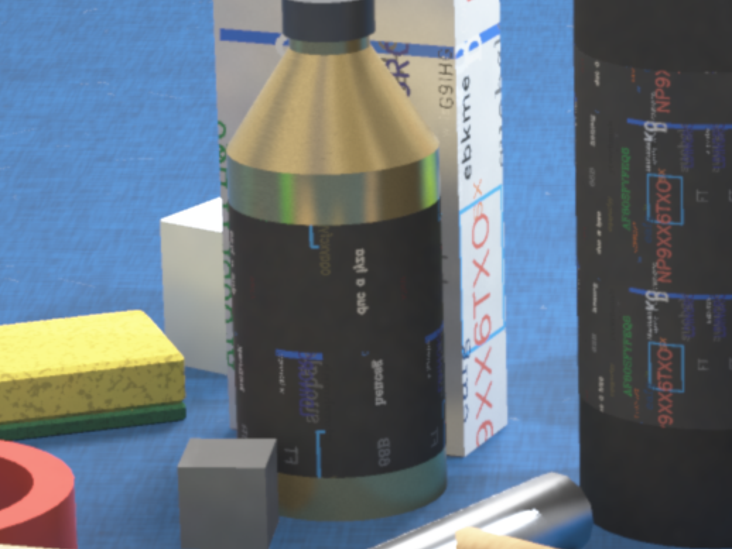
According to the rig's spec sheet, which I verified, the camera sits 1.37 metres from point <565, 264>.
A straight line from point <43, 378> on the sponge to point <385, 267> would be 0.13 metres long.
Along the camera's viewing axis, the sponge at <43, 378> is 1.22 metres out.
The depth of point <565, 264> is 1.37 metres.
